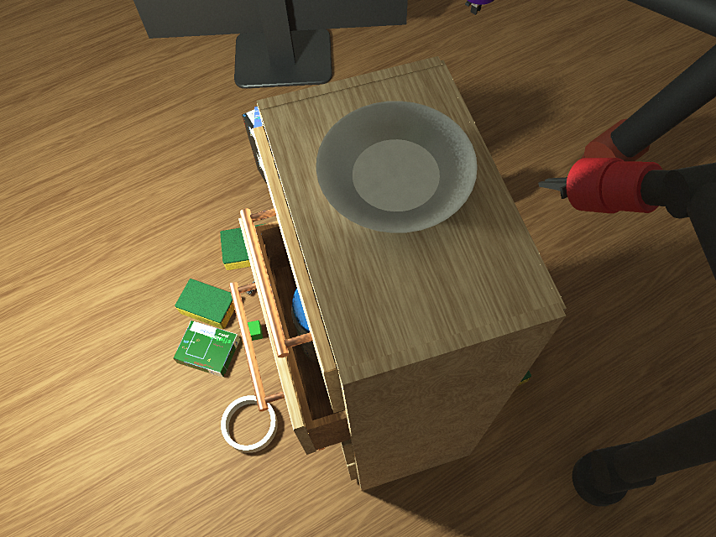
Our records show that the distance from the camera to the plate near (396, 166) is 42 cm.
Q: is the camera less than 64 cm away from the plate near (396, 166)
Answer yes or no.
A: yes
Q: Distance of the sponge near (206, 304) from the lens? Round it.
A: The camera is 84 cm from the sponge near (206, 304).
